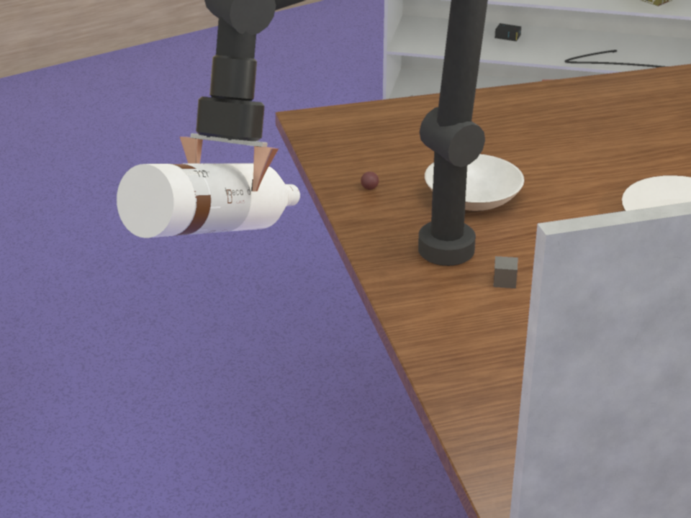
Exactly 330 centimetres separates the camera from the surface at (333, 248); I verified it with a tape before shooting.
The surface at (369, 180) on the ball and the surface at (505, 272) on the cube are 35 centimetres apart.
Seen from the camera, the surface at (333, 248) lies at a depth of 330 centimetres.
